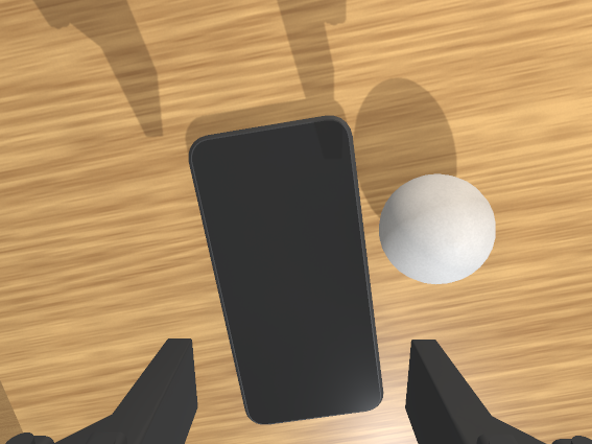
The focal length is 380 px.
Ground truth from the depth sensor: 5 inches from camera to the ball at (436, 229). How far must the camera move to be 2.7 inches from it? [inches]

2.3

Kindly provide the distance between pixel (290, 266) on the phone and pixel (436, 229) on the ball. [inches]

2.6

